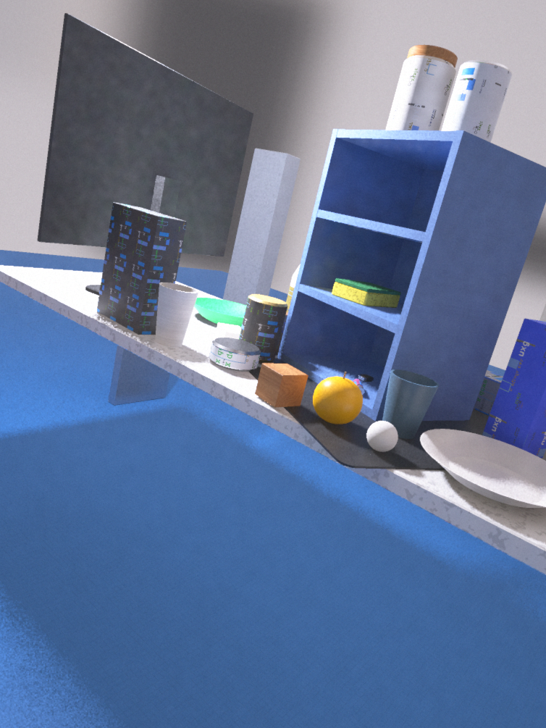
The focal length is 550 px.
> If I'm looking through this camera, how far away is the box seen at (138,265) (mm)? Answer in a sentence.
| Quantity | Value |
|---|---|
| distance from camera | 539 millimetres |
Along the camera's viewing axis, the box seen at (138,265) is 539 millimetres out.
